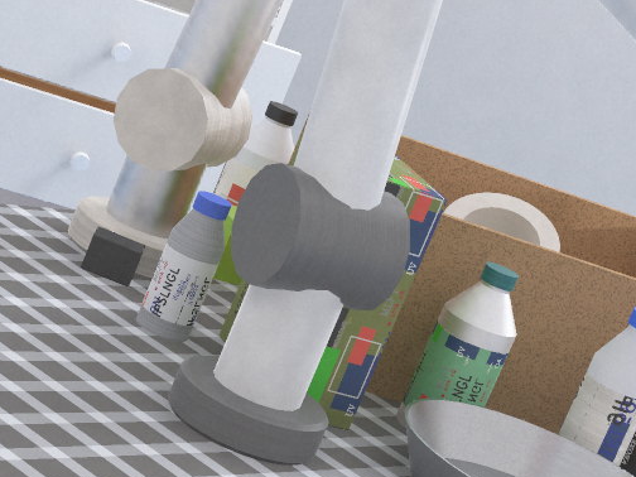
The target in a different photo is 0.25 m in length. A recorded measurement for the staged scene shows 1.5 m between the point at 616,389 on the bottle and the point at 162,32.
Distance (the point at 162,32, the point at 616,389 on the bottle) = 1.5 m
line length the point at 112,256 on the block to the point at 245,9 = 0.24 m
